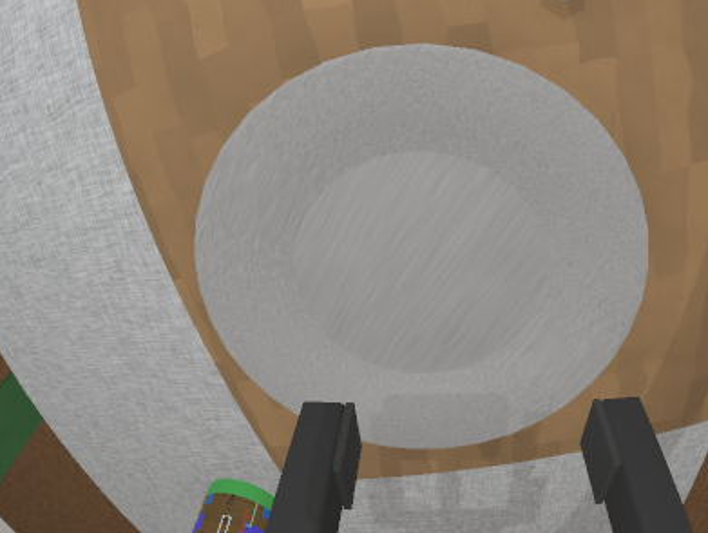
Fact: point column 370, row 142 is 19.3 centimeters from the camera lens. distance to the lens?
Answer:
It's 19.3 centimeters away.
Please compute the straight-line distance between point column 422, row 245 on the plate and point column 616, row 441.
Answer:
13.4 centimeters
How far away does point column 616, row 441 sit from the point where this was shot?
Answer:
10 centimeters.
